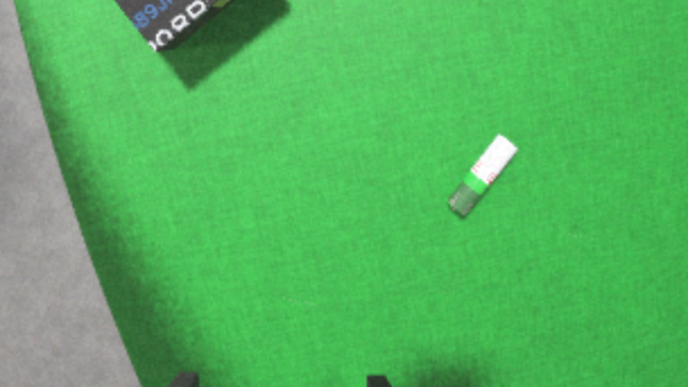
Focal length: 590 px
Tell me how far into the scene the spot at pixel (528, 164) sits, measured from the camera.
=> 349 mm
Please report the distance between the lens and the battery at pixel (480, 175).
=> 335 mm
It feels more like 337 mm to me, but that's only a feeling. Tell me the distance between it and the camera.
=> 335 mm
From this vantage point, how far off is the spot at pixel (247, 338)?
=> 372 mm
